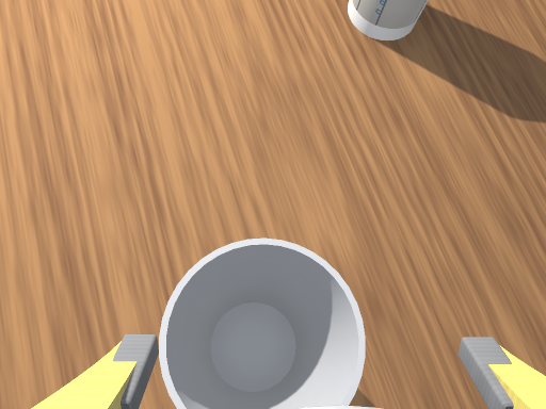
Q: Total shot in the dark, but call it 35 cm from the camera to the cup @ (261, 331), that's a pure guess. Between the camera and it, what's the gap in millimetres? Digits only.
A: 290
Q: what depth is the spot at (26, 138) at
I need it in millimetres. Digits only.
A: 327
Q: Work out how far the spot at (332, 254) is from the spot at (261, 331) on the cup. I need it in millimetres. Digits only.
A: 76
